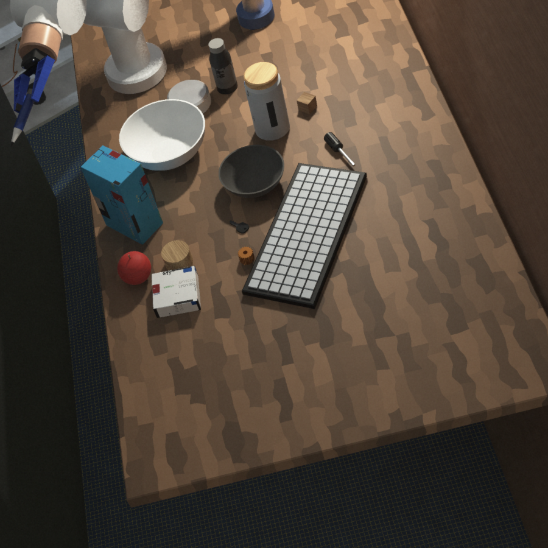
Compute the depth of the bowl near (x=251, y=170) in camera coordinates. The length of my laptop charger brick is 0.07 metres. 1.91 metres
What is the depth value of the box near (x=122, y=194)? 1.76 metres
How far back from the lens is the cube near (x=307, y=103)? 1.96 metres
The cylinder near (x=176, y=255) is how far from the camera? 1.79 metres
